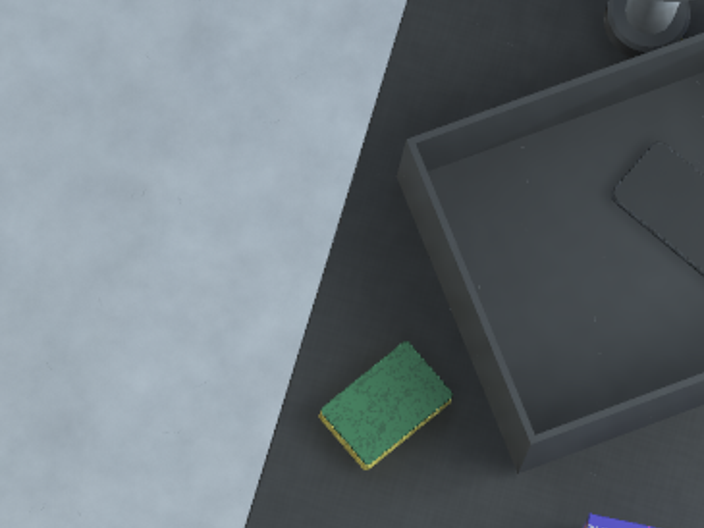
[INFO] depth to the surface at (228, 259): 17 feet
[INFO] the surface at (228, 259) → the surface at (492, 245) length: 3 feet
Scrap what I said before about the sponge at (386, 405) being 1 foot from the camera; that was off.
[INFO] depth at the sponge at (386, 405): 14 feet
